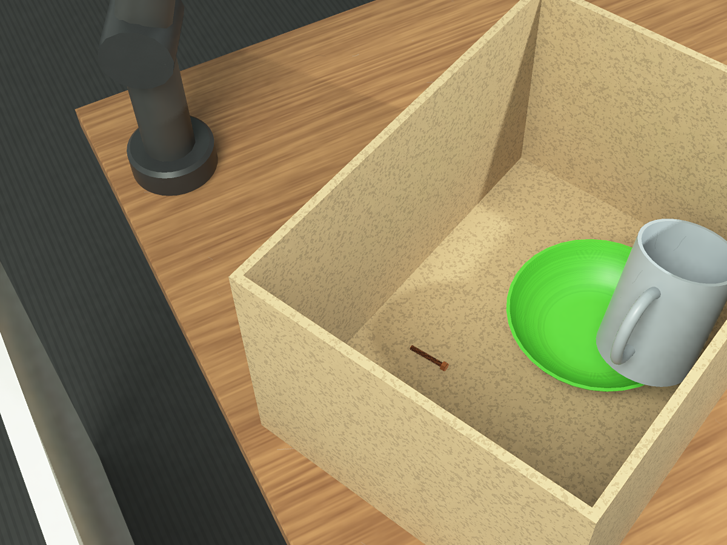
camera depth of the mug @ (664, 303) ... 83 cm
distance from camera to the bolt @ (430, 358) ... 97 cm
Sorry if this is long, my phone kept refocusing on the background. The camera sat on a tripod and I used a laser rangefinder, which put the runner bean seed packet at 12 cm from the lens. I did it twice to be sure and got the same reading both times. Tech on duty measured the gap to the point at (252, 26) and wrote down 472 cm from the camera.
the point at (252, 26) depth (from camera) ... 472 cm
